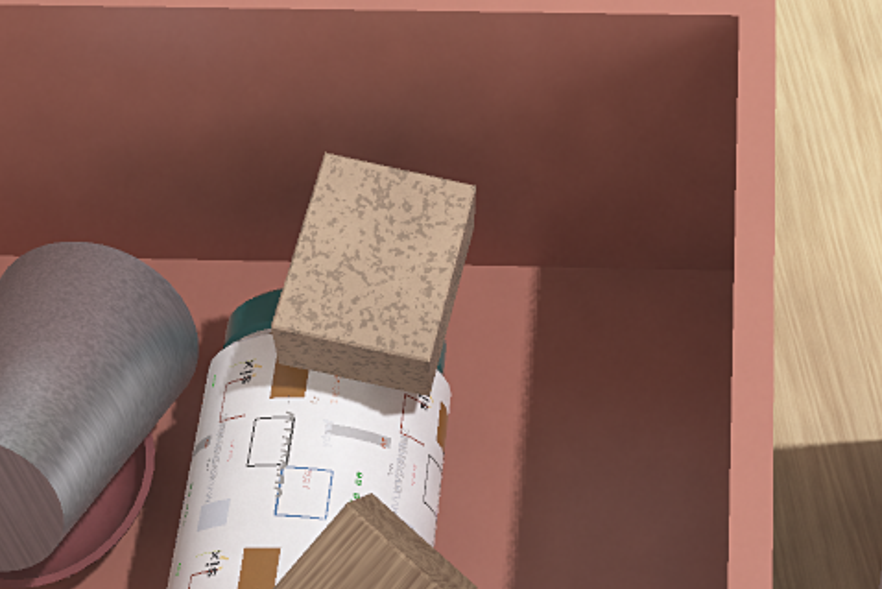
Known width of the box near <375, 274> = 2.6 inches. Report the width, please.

2.6 inches

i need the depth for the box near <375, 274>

29 inches

